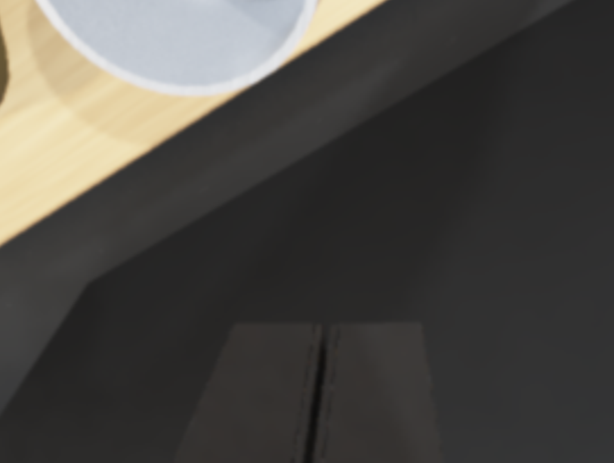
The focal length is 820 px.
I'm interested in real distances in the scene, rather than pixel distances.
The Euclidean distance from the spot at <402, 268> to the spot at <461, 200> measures 10 cm.
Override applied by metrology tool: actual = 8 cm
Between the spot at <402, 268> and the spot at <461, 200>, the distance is 8 cm.
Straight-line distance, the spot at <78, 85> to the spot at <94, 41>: 8 cm.
